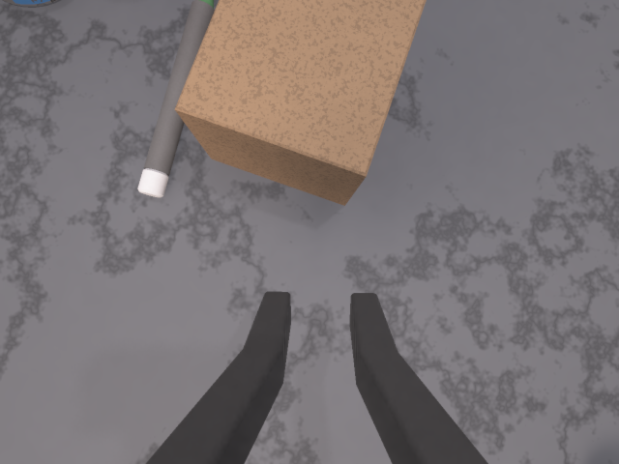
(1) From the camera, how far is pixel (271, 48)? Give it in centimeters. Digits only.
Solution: 12.8
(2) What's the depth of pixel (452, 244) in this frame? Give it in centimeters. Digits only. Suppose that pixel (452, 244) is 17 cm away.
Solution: 17
